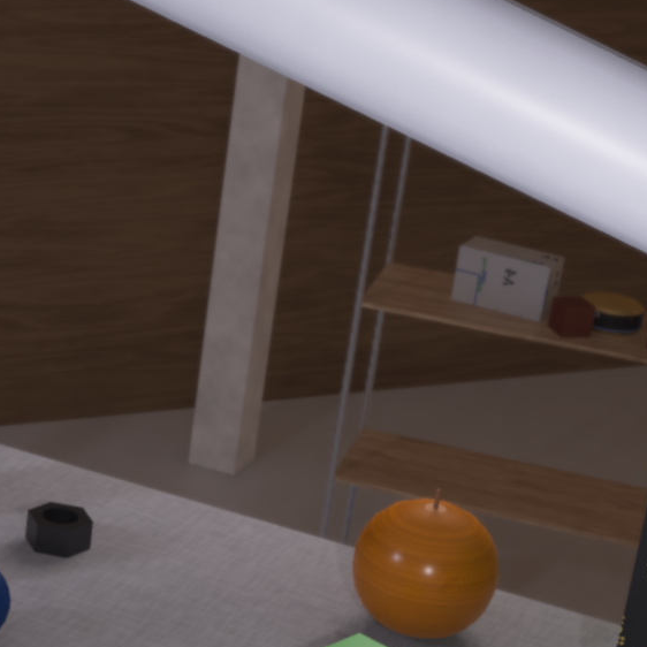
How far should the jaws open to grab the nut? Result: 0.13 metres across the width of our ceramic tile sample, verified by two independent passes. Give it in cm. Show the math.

Distance from the camera ≈ 115.9 cm
Opposite edges: (27, 524), (91, 535)
Apparent size = √((91 − 27)² + (535 − 524)²) = 65 px
Focal length ≈ 2120 px
Actual size = distance from the camera × apparent size / focal length = 115.9 × 65 / 2120 = 3.6 cm
